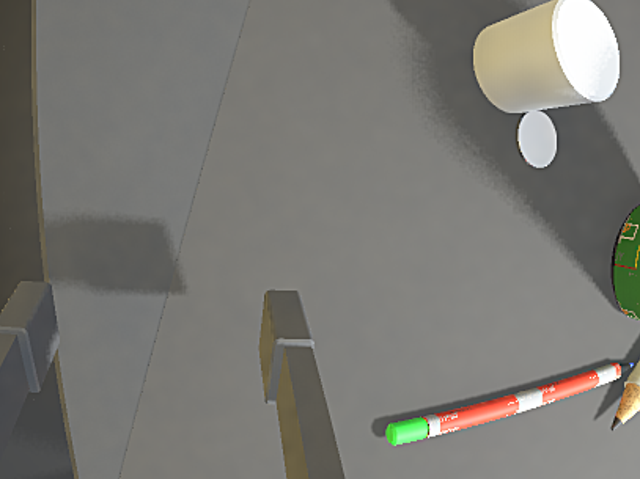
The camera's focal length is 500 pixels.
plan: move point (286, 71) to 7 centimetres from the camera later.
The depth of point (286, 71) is 14 centimetres.
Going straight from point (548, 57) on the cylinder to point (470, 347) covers 10 centimetres.
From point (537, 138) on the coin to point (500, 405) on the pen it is 10 centimetres.
